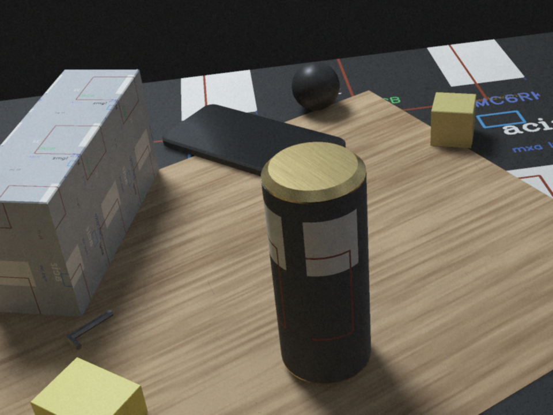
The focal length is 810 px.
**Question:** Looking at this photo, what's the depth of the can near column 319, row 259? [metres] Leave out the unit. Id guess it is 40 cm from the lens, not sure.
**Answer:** 0.407

